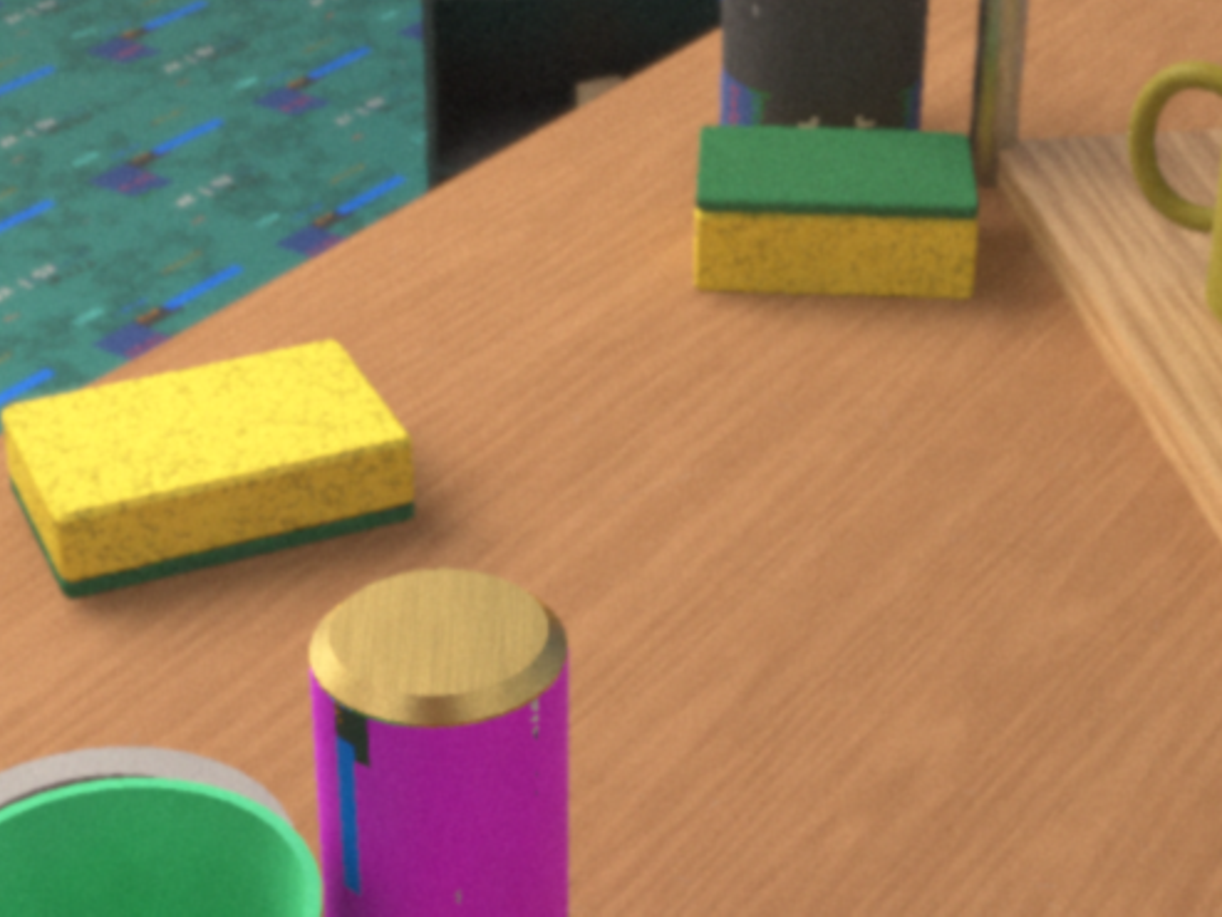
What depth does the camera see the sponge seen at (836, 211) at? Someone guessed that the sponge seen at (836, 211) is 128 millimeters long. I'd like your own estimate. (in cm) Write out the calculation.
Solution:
Real size ≈ 10.1 cm
Edges: (697, 207), (977, 216)
Size in pixels = √((977 − 697)² + (216 − 207)²) = 280 px
Focal length ≈ 2620 px
Distance = focal length × real size / size in pixels = 2620 × 10.1 / 280 = 94.5 cm
